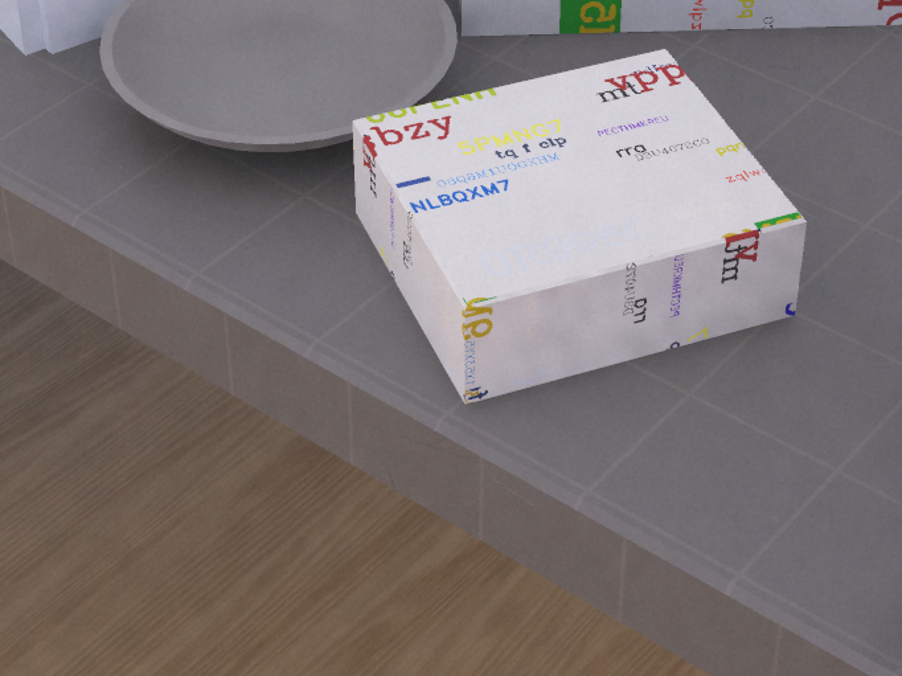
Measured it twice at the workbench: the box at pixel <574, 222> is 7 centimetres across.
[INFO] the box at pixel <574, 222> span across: 7 centimetres
